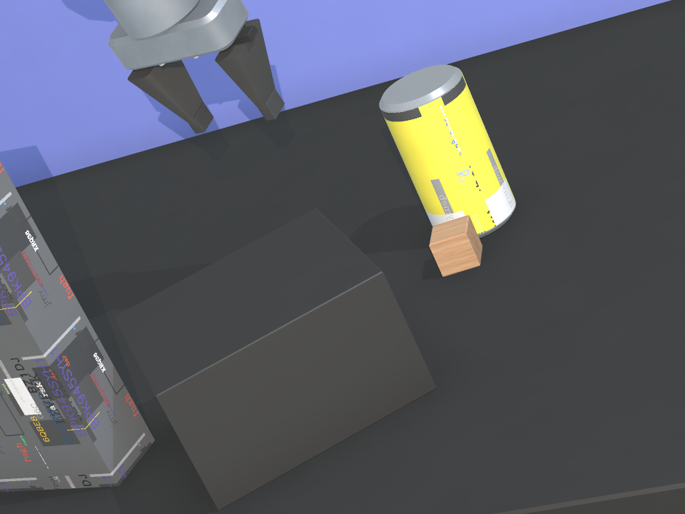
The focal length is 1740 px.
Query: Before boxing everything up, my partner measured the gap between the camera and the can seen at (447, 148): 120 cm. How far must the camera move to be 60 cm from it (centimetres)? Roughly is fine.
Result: 60
